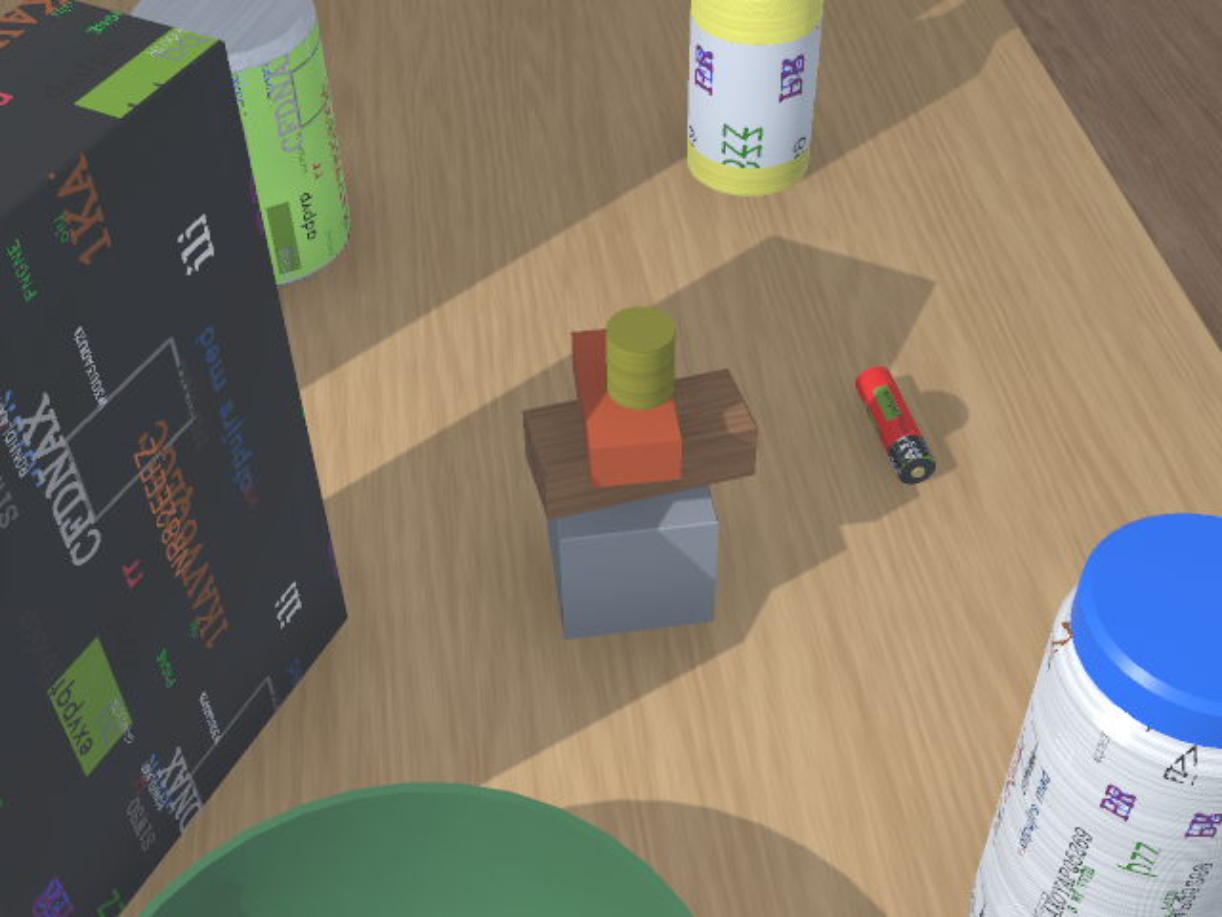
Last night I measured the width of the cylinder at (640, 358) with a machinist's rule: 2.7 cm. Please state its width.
2.7 cm
